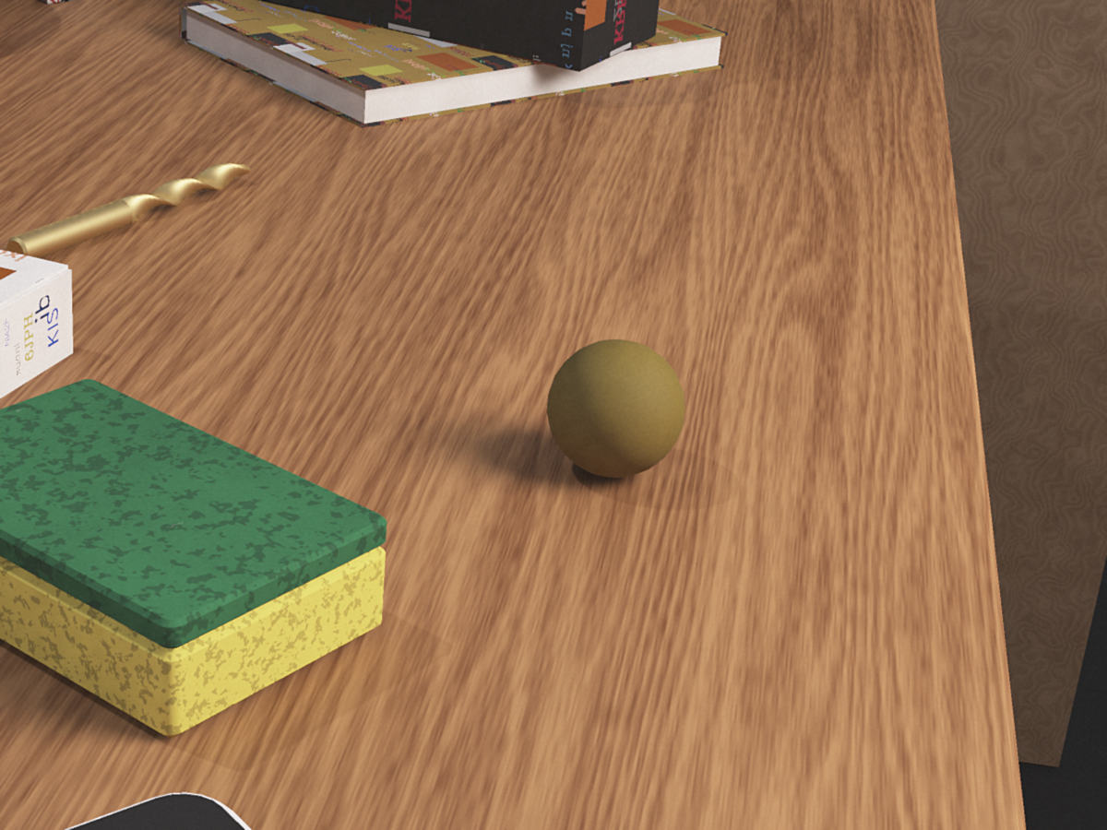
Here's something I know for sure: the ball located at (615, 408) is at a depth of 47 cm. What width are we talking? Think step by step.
Depth: about 47.0 cm (from the question)
Edges: (547, 408), (684, 408)
Size in pixels = 684 - 547 = 137 px
Focal length: about 2050 px
Physical size = depth * size in pixels / focal length = 47.0 * 137 / 2050 = 3.1 cm
